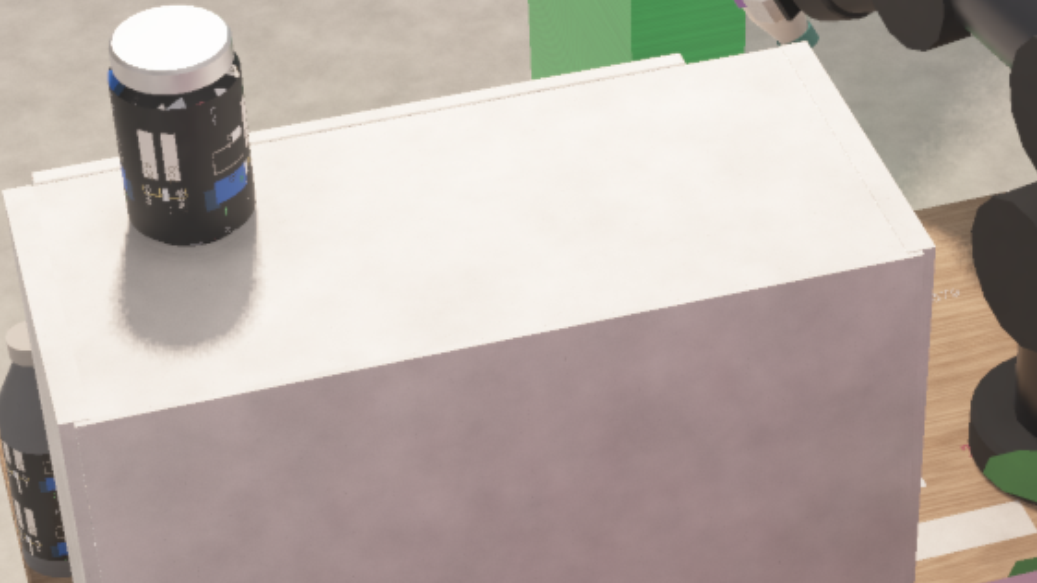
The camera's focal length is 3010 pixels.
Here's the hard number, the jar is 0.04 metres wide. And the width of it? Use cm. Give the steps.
Real size ≈ 4.0 cm (given)
There's nothing to calculate: the width is 4.0 cm.
